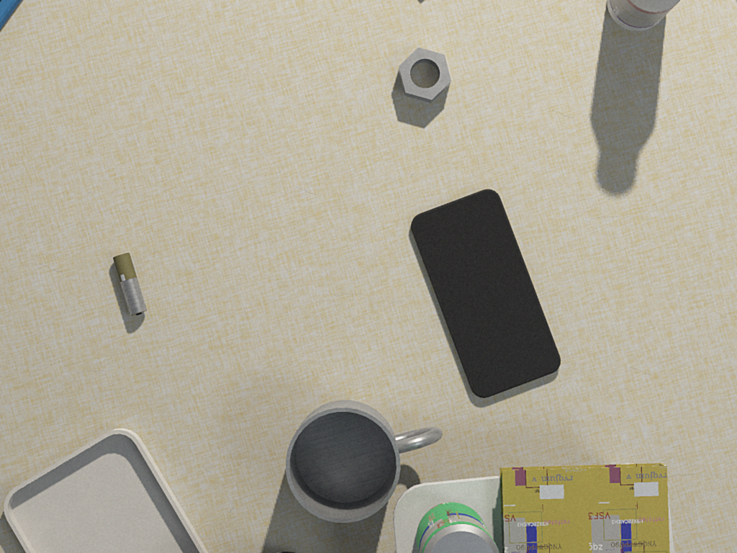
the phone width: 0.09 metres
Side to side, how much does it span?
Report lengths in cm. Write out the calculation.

Physical size = 9.0 cm (from the question)
So the width is 9.0 cm.
